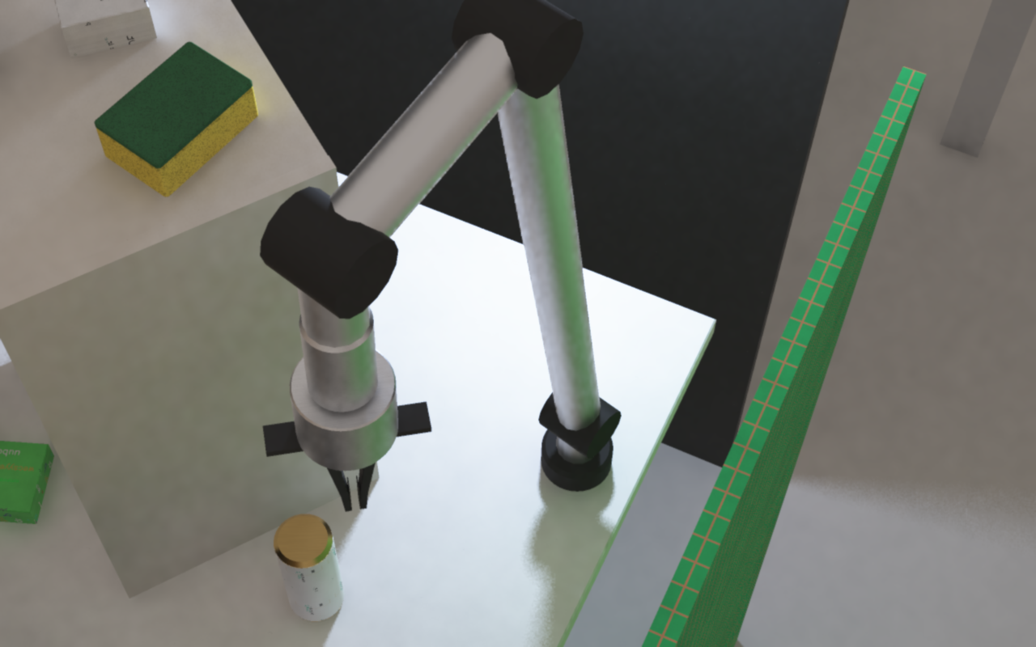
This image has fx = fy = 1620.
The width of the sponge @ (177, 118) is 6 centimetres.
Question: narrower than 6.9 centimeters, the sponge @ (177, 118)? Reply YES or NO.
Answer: YES

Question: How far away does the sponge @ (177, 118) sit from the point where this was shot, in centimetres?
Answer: 93.8 centimeters

